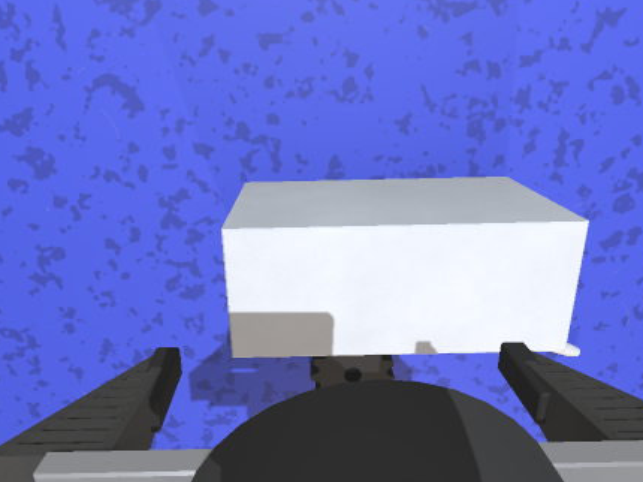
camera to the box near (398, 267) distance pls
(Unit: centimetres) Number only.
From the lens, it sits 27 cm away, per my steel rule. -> 27
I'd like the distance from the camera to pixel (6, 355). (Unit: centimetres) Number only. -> 41.2
